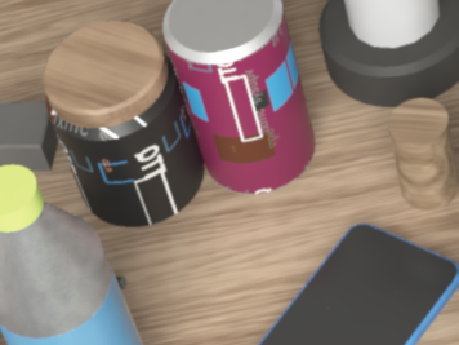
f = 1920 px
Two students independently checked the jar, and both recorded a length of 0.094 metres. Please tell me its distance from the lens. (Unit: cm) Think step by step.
Real size = 9.4 cm (as stated)
Edge pixels: (89, 25), (155, 222)
Size in pixels = sqrt((155 - 89)^2 + (222 - 25)^2) = 208 px
Distance = focal length * real size / size in pixels = 1920 * 9.4 / 208 = 86.8 cm
